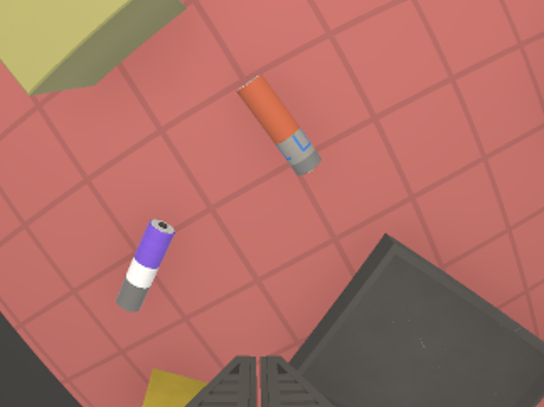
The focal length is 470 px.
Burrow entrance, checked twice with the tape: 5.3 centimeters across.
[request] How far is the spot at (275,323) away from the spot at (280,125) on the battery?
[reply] 11.3 centimeters
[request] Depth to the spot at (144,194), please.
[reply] 23.2 centimeters
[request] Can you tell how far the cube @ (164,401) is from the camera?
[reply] 23.6 centimeters
